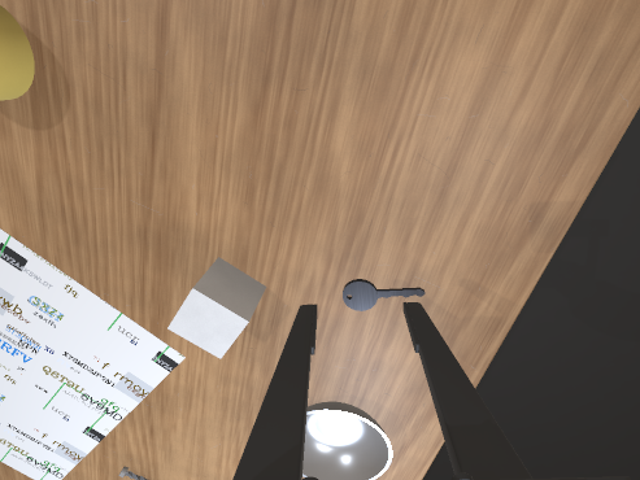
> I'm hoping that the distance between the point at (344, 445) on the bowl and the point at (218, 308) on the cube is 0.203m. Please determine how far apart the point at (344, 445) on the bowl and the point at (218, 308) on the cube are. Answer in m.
0.194m
